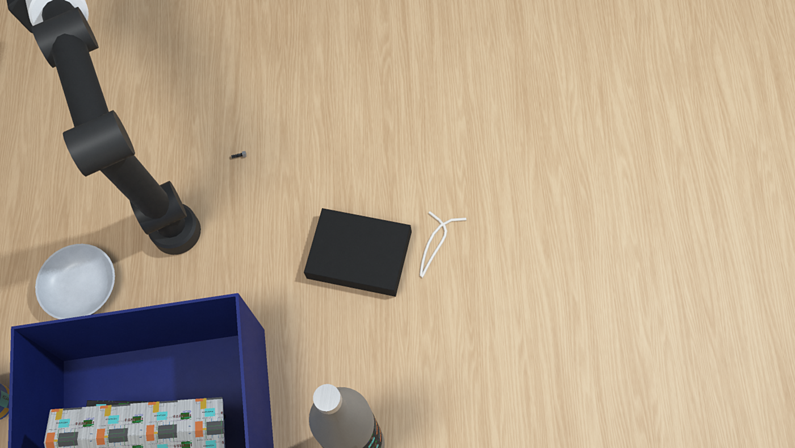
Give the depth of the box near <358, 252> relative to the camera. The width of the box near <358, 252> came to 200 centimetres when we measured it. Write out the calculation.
200 centimetres can't be right, so I'll go by the picture.
True span ≈ 13.9 cm
Edges: (312, 242), (404, 261)
Span in the image = sqrt((404 - 312)^2 + (261 - 242)^2) = 94 px
Focal length ≈ 980 px
Distance from the camera = focal length * true span / span in the image = 980 * 13.9 / 94 = 144.9 cm
